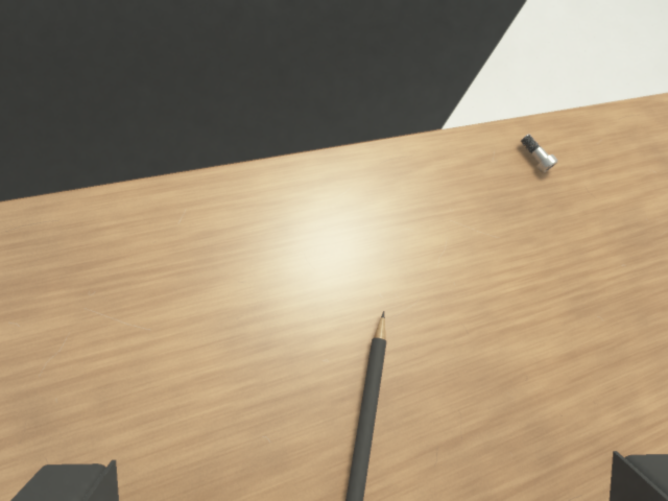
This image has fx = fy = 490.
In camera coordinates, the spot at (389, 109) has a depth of 87.9 cm.
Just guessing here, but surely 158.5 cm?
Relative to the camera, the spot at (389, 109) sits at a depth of 87.9 cm.
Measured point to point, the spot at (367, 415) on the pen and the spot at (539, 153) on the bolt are 21.2 cm apart.
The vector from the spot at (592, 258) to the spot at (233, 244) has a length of 22.2 cm.
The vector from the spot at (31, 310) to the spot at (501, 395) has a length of 23.3 cm.
